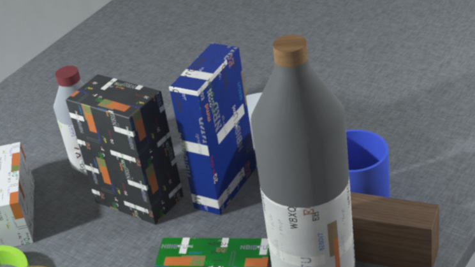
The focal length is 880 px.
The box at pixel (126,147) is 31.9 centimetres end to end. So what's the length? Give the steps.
True span: about 31.9 cm, as given
So the length is 31.9 cm.
